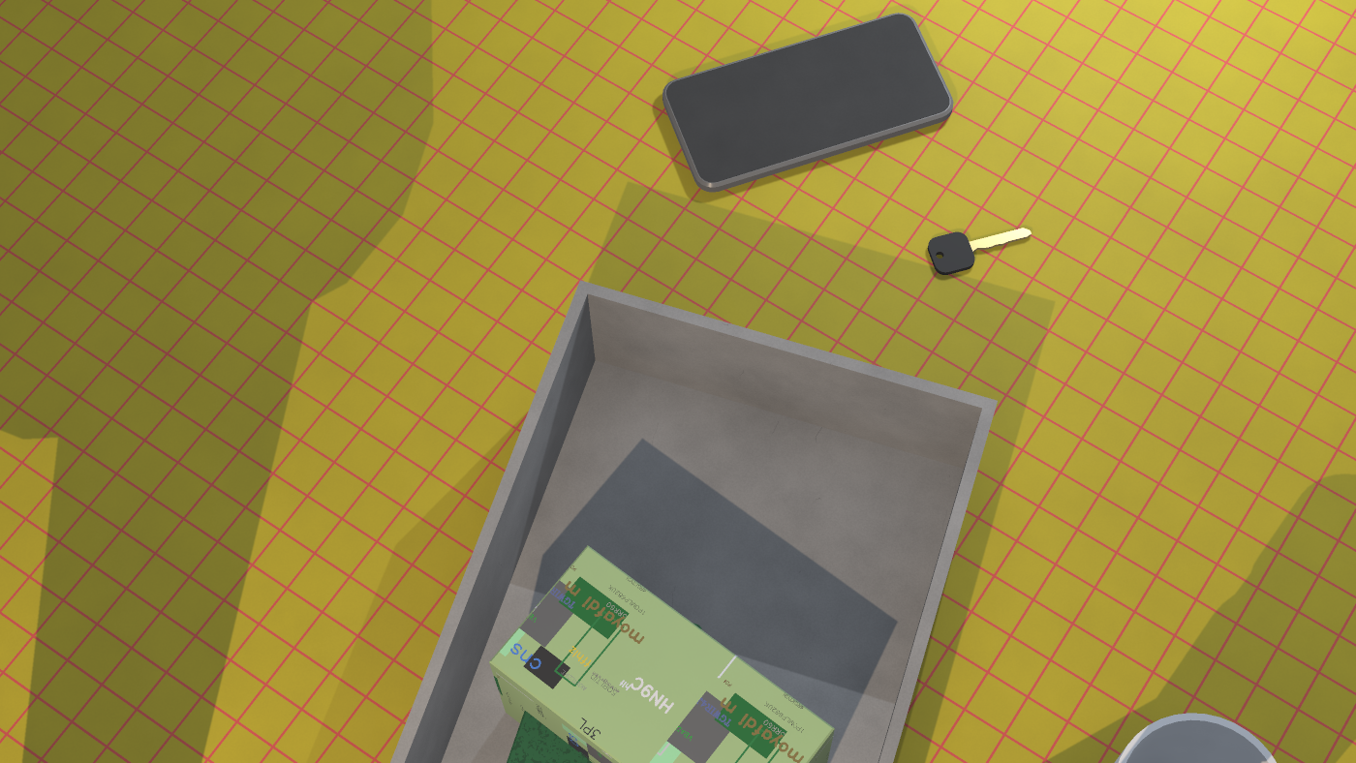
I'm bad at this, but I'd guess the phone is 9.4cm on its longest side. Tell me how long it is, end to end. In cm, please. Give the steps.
Distance from the camera ~ 106.1 cm
Edge pixels: (678, 141), (934, 61)
Size in pixels = sqrt((934 - 678)**2 + (141 - 61)**2) = 268 px
Focal length ~ 2030 px
Real size = distance from the camera * size in pixels / focal length = 106.1 * 268 / 2030 = 14.0 cm
